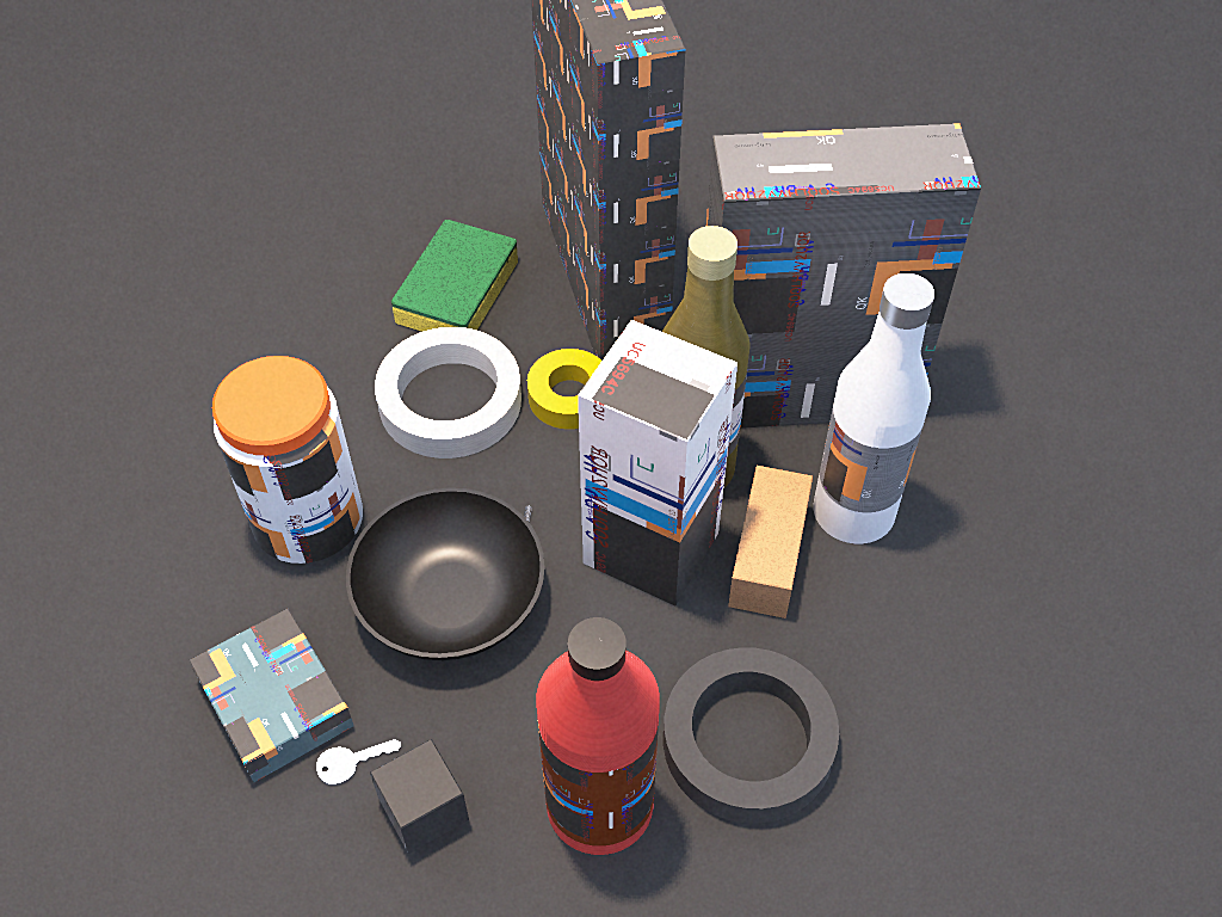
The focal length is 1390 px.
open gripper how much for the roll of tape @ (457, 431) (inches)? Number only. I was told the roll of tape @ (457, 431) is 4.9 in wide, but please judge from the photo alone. 4.2
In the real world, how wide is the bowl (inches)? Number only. 5.2
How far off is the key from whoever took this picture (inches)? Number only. 35.2
